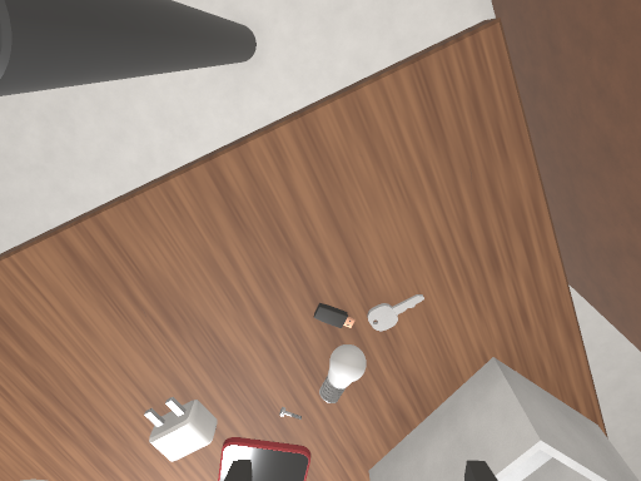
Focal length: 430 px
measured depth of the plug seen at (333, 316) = 12.3 in
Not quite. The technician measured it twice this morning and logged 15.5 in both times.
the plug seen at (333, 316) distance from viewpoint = 15.5 in
